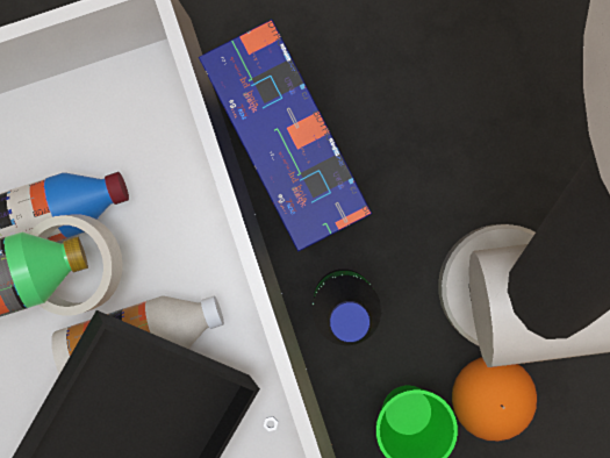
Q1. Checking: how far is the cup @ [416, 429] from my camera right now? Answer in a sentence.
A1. The z-distance from the camera to the cup @ [416, 429] is 938 millimetres.

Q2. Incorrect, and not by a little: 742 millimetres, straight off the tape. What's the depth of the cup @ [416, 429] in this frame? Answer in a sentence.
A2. Relative to the camera, the cup @ [416, 429] sits at a depth of 742 millimetres.

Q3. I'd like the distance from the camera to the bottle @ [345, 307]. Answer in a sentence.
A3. In camera coordinates, the bottle @ [345, 307] has a depth of 563 millimetres.

